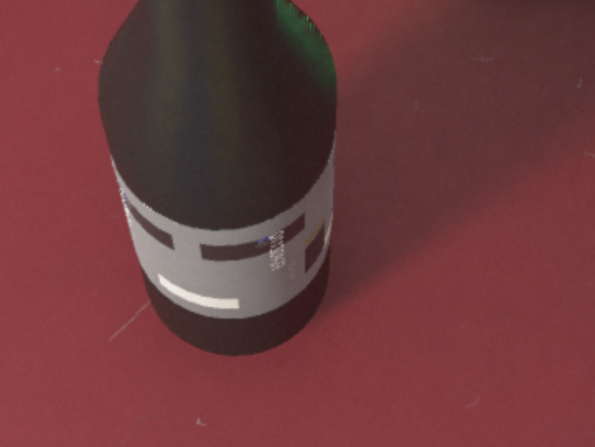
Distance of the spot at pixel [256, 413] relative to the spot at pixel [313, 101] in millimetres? 155
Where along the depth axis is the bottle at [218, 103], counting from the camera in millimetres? 397
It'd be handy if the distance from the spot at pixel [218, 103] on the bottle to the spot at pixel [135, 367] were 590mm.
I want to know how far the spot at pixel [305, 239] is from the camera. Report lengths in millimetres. 479
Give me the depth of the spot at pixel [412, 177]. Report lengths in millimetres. 573
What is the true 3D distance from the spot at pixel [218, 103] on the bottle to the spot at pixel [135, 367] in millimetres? 173
